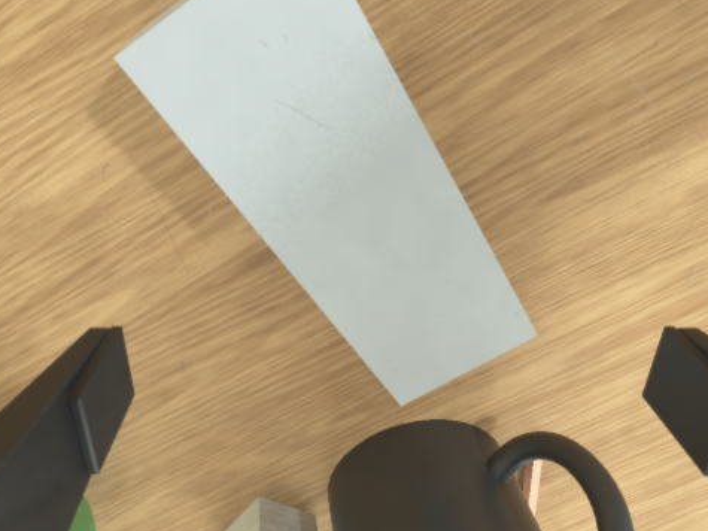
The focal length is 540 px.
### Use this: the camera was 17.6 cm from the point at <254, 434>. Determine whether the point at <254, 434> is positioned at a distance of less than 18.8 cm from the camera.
yes

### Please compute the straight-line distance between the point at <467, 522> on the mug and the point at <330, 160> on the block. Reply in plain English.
It comes to 11.2 cm.

